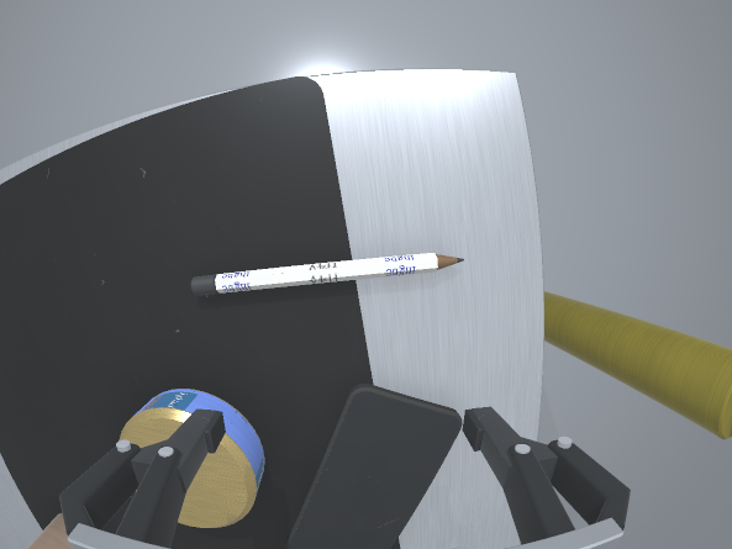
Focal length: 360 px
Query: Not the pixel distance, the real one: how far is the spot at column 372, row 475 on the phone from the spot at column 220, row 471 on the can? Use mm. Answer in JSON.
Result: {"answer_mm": 88}
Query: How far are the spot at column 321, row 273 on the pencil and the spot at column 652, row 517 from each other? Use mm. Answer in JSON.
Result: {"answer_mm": 2058}
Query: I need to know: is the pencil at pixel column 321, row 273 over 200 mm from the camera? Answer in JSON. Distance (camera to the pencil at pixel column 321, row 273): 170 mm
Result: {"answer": false}
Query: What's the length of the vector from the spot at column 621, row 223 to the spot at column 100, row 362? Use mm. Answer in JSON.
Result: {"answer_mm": 1160}
